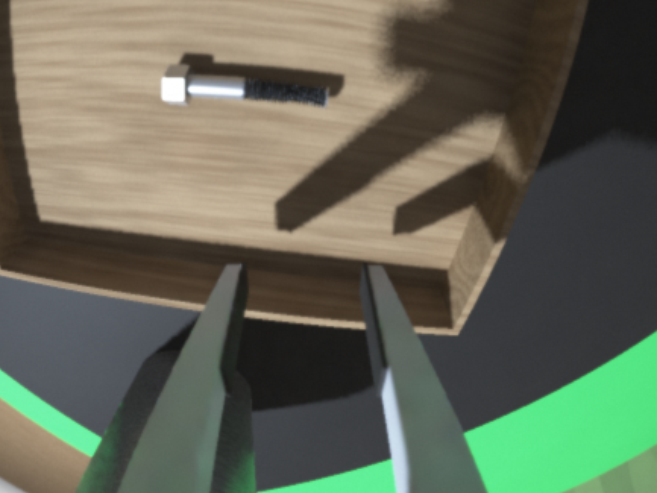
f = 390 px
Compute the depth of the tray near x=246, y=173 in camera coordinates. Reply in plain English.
It's about 109 millimeters away.
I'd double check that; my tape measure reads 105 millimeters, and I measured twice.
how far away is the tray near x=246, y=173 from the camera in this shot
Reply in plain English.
According to the information above, 105 millimeters.
